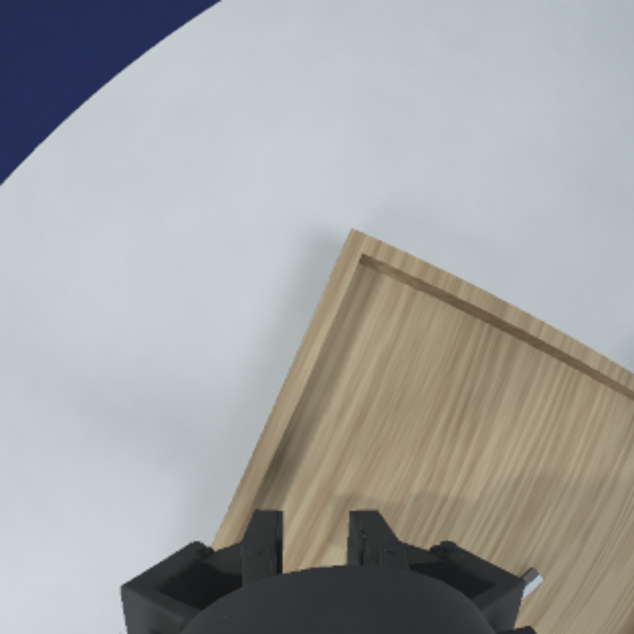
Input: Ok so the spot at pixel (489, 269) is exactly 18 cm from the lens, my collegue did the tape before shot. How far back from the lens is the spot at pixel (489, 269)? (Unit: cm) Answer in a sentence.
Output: The camera is 18 cm from the spot at pixel (489, 269).
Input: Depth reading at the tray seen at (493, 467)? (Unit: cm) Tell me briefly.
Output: 17.3 cm from the camera.
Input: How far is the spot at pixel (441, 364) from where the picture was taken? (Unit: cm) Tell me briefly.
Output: 17.4 cm.
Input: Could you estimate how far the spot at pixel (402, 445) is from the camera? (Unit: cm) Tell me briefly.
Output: 17.2 cm from the camera.
